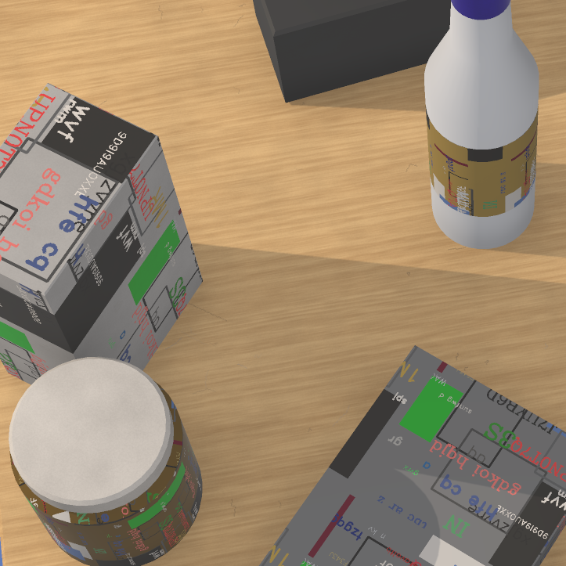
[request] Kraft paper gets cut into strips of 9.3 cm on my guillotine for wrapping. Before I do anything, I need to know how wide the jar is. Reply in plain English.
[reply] Measured across, the jar comes to 8.4 cm.
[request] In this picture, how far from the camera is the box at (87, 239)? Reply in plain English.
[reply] Measured from the camera, the box at (87, 239) is 93.9 cm away.
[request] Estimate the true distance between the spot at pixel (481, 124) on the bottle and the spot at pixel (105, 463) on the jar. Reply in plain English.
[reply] Taking depth into account, the spot at pixel (481, 124) on the bottle and the spot at pixel (105, 463) on the jar are 25.4 cm apart.
